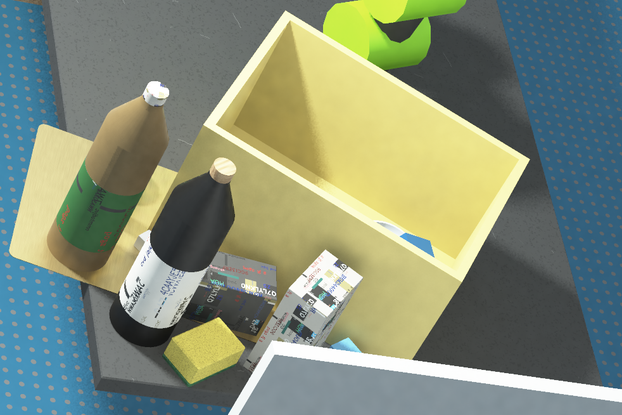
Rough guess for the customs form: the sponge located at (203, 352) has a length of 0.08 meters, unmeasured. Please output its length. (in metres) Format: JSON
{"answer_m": 0.1}

